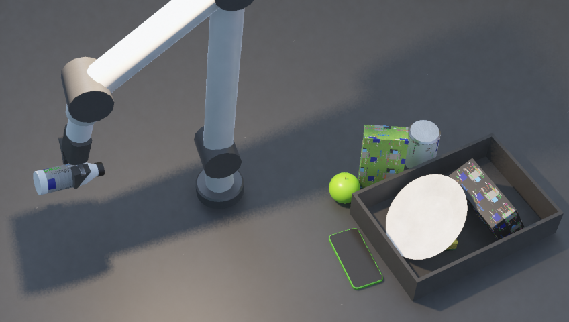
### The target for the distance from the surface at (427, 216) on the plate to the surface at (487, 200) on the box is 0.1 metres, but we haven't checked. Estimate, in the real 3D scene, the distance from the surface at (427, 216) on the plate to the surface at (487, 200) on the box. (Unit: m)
0.14 metres

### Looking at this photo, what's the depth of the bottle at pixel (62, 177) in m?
1.94 metres

